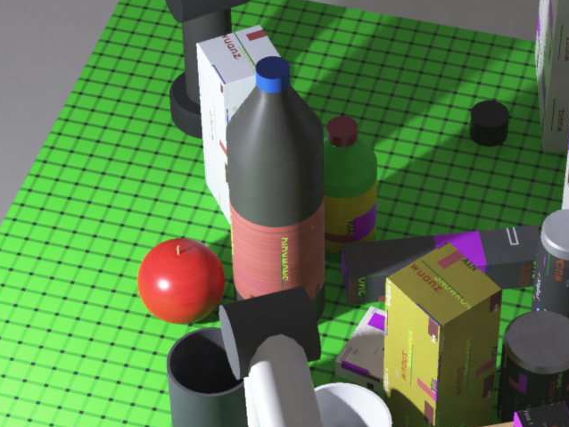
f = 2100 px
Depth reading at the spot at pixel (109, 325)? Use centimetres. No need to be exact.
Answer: 204 cm
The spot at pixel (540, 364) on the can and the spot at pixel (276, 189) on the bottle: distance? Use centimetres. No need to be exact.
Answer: 28 cm
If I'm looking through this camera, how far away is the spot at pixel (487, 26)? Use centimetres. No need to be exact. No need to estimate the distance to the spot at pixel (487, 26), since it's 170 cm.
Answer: 170 cm
